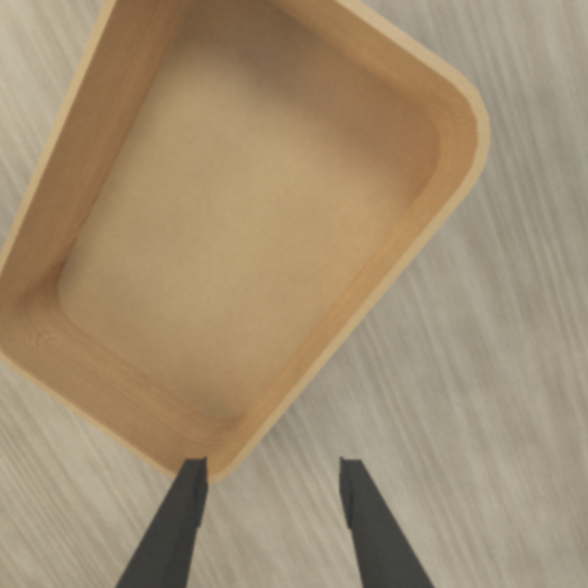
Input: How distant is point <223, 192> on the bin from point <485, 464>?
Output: about 0.228m
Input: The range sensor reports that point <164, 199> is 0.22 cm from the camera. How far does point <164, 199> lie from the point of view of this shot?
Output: That 0.22 cm doesn't fit this picture. I'd estimate 0.223m.
